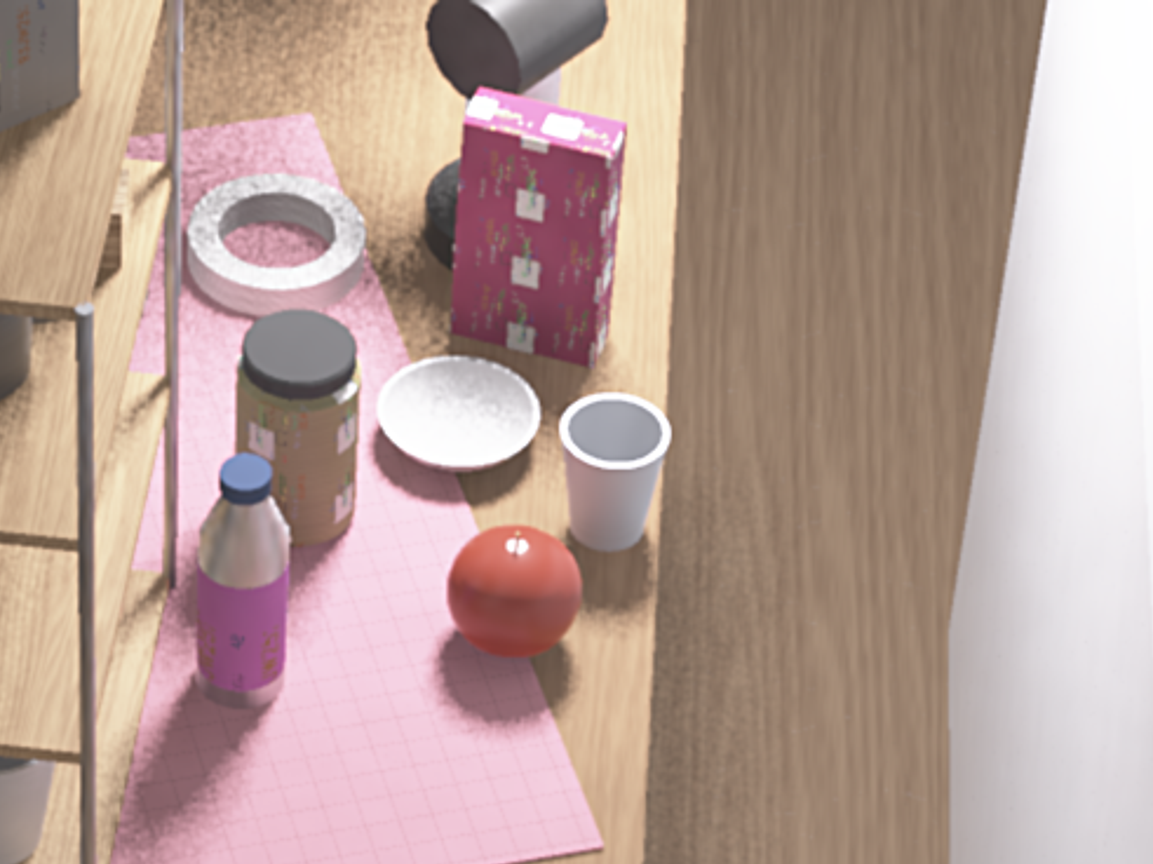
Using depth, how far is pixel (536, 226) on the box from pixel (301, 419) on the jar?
0.24 meters

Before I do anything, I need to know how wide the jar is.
0.07 meters

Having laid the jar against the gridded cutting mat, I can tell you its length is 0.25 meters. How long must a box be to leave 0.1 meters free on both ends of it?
0.45 meters

